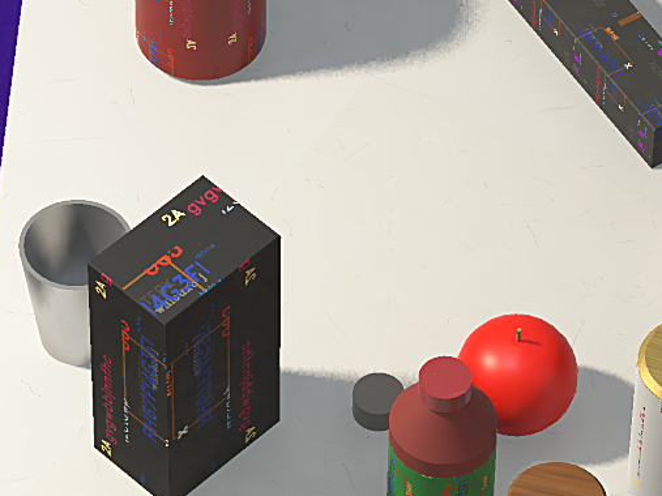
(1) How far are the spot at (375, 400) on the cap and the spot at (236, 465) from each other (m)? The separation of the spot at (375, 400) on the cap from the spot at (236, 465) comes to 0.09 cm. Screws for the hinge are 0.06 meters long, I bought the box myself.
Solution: I think there's been a mix-up: it looks like 0.09 meters, not 0.09 cm.
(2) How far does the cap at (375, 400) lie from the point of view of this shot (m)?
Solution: approximately 3.39 meters
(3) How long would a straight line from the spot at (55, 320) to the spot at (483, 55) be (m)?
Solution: approximately 0.35 meters
